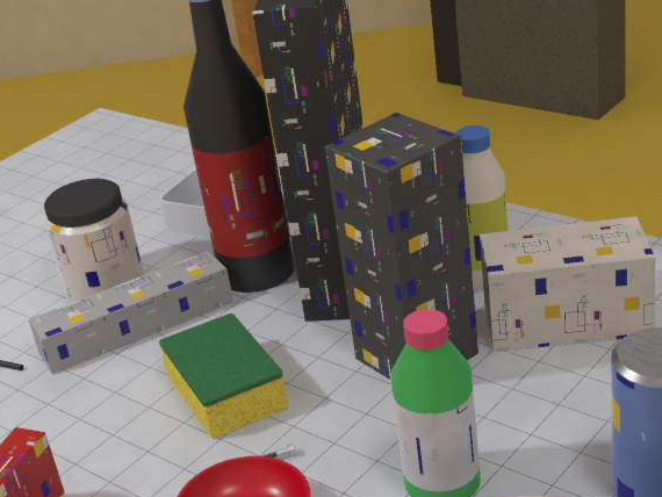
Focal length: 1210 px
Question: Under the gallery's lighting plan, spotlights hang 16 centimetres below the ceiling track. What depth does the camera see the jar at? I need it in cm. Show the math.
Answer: Physical span ≈ 11.0 cm
Edge pixels: (76, 181), (107, 288)
Apparent span = √((107 - 76)² + (288 - 181)²) = 111 px
Depth = focal length × physical span / apparent span = 1210 × 11.0 / 111 = 119.9 cm
